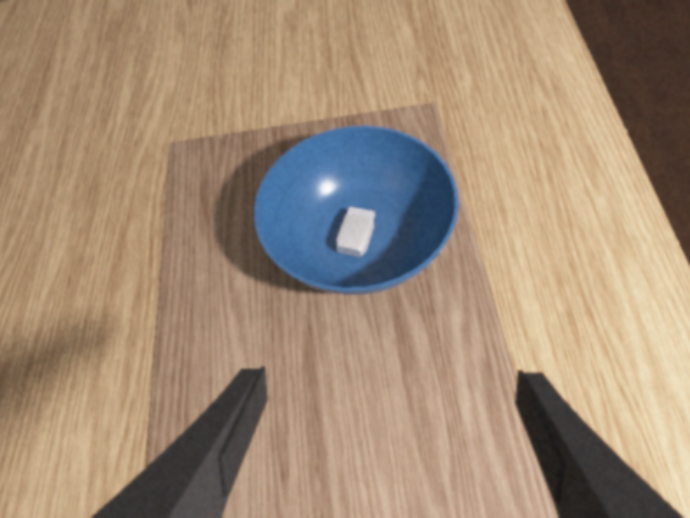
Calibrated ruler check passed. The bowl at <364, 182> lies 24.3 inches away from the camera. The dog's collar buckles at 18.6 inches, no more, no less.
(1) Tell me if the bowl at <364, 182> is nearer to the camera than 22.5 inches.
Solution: No.
